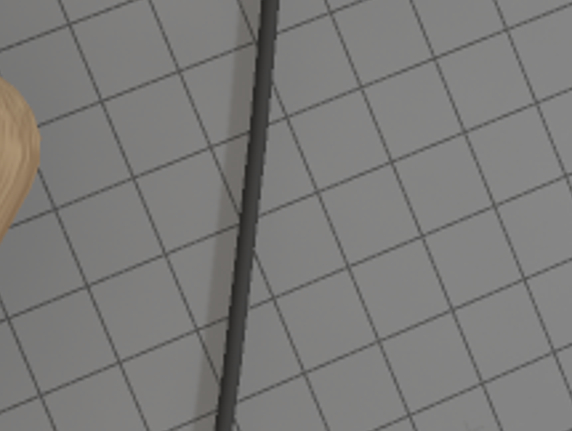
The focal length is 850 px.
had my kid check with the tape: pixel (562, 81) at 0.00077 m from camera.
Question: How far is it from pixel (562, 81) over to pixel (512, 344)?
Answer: 0.056 m

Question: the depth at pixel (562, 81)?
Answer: That 0.00077 m doesn't fit this picture. I'd estimate 0.173 m.

